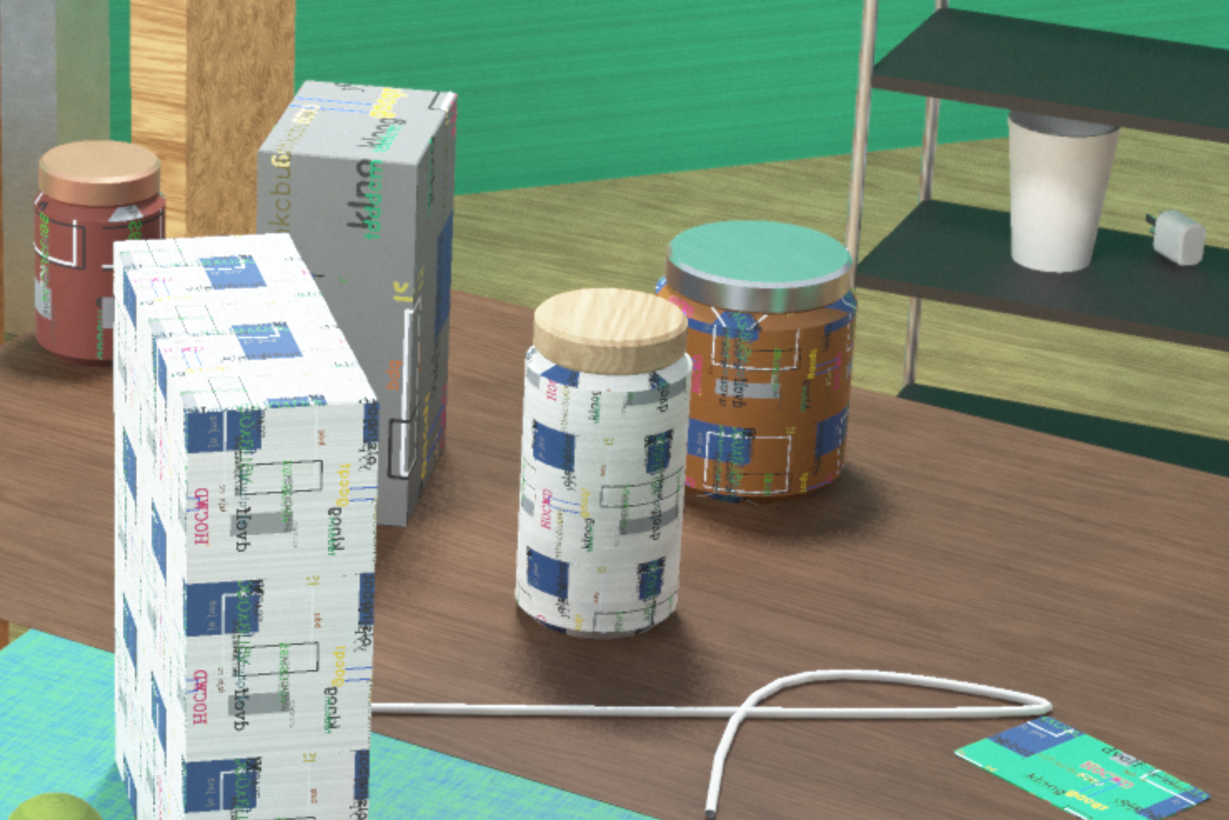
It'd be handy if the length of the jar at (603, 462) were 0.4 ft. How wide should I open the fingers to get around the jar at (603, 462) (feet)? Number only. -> 0.2
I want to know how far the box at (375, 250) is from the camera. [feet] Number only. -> 5.7
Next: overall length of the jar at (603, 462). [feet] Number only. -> 0.5
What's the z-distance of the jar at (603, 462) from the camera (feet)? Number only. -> 5.5
